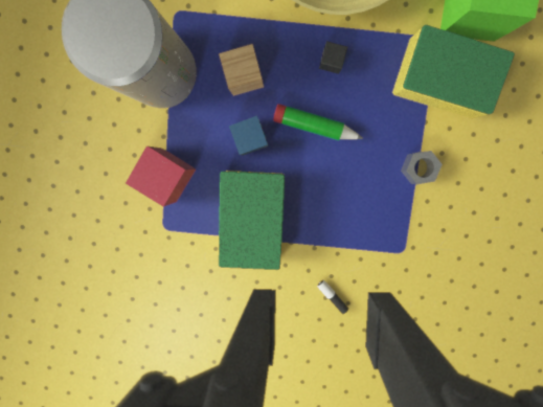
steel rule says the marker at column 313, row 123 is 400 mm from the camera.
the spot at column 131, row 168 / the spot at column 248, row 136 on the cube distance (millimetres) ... 160
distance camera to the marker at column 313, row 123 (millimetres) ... 400
